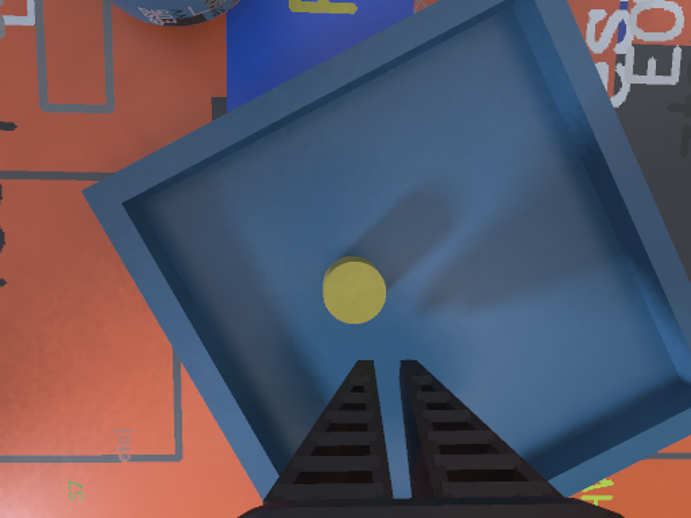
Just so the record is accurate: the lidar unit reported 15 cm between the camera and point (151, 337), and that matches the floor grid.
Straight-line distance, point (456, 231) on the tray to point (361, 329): 4.2 cm.
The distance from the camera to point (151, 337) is 15 cm.
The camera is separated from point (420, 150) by 14.4 cm.
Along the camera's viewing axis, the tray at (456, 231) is 14.7 cm out.
